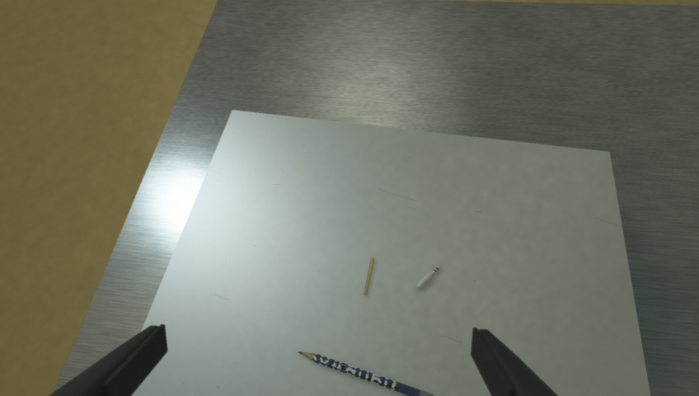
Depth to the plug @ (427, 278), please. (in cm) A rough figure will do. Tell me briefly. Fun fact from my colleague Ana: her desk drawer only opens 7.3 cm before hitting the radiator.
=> Around 41 cm.
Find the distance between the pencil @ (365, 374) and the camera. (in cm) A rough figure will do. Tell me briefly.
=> Estimated at 36 cm.
